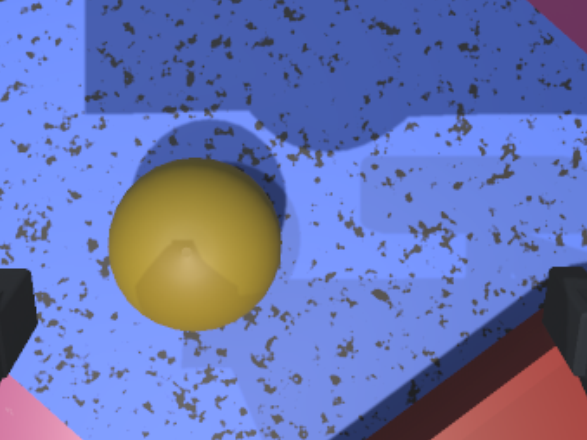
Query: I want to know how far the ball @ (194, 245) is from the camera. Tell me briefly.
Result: Looks like 21.1 centimeters.
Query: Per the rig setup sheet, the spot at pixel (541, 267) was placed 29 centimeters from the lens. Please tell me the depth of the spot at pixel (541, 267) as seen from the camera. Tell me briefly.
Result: Using the given value, 29 centimeters.
